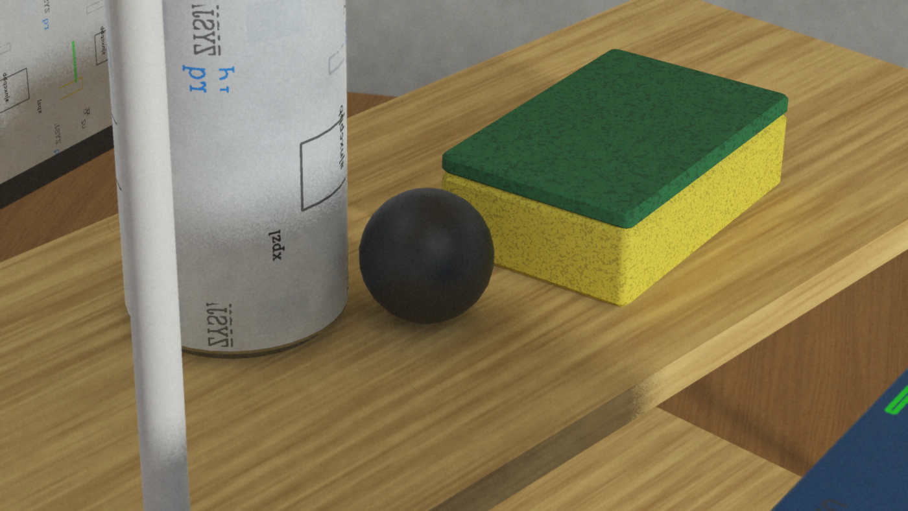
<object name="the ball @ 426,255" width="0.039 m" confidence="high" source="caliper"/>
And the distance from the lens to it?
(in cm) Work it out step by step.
Real size = 3.9 cm (from the question)
Edges: (378, 207), (474, 303)
Apparent size = sqrt((474 - 378)^2 + (303 - 207)^2) = 136 px
Focal length ≈ 2080 px
Distance from the camera = focal length * real size / apparent size = 2080 * 3.9 / 136 = 59.6 cm
